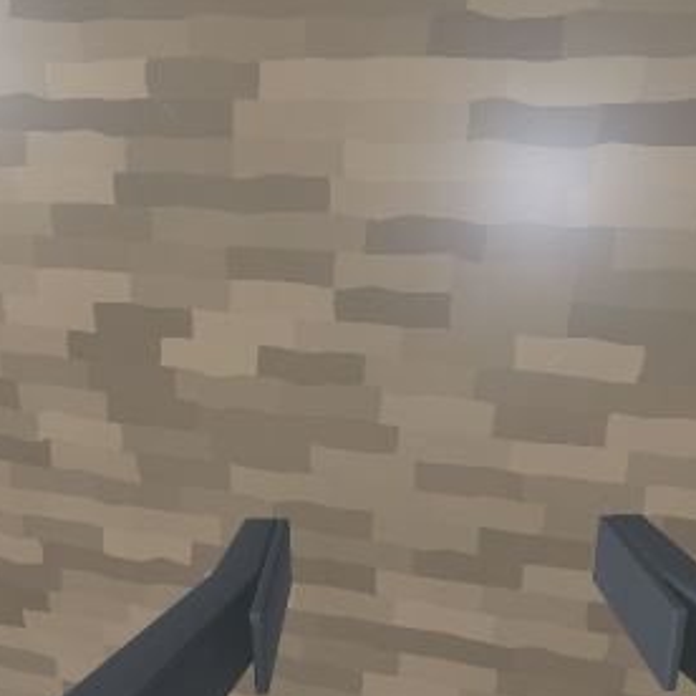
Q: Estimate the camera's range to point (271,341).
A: 25.9 cm.
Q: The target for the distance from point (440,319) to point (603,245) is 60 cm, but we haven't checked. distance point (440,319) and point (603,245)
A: 6.4 cm.
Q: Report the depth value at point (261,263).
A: 25.5 cm.
